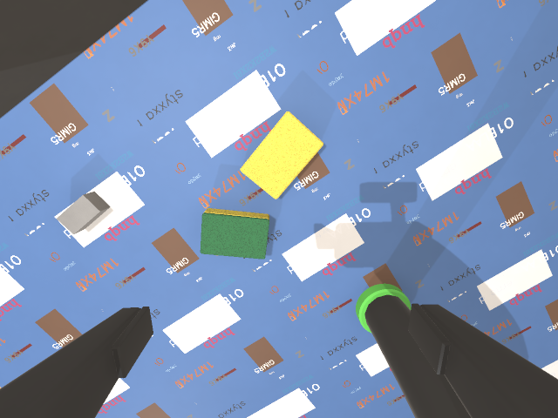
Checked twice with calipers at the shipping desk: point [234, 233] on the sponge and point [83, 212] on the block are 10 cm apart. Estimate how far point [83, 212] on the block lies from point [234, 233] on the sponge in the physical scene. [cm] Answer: I get 10 cm.
